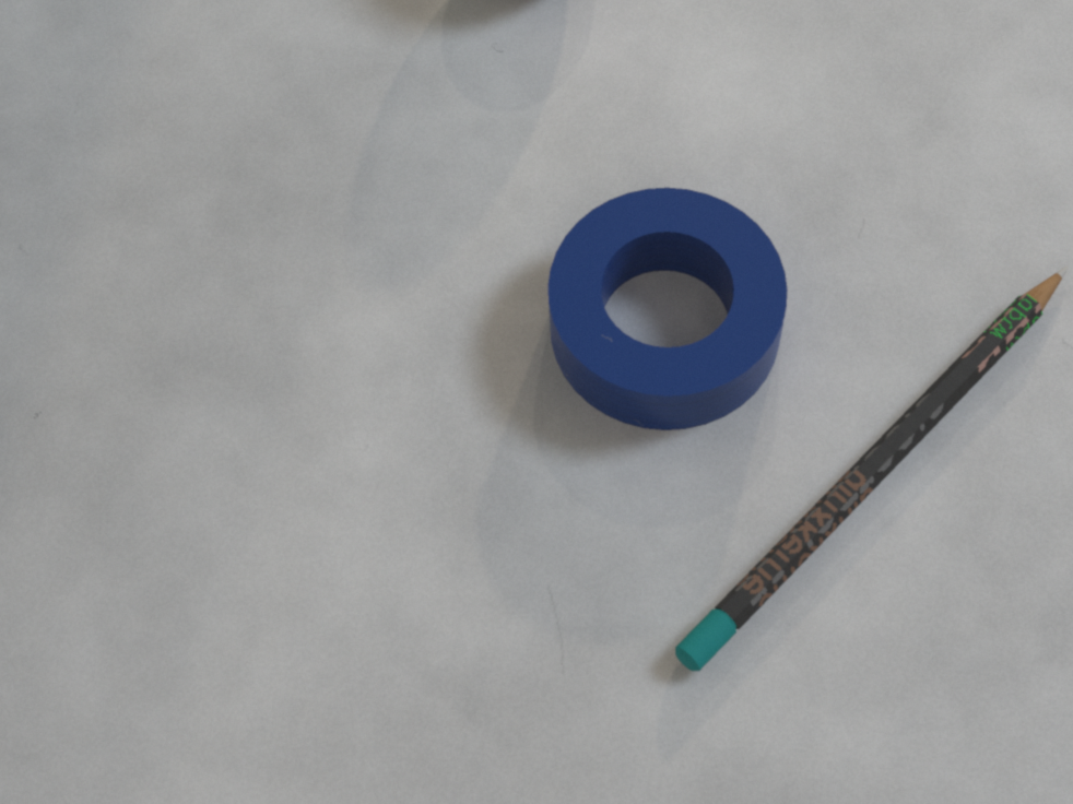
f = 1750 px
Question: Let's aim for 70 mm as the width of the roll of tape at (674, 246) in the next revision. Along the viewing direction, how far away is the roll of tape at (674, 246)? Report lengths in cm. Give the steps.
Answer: Actual size ≈ 5.7 cm
Edges: (549, 309), (786, 309)
Size in pixels = 786 - 549 = 237 px
Distance from the camera = focal length * actual size / size in pixels = 1750 * 5.7 / 237 = 42.1 cm
